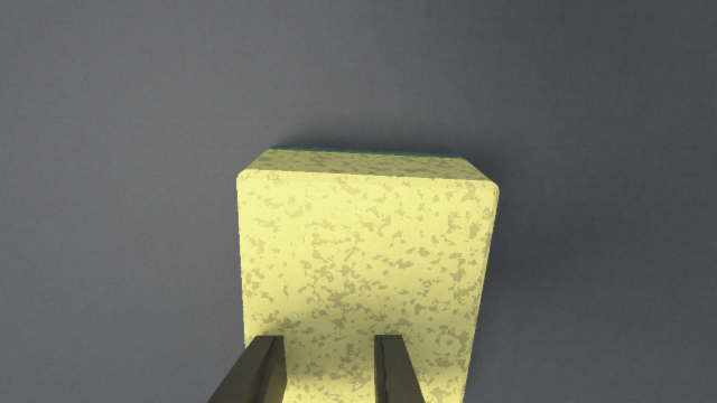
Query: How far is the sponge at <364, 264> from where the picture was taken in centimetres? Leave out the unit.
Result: 10.7
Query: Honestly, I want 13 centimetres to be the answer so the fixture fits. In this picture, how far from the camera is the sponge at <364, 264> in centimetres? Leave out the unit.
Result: 10.7
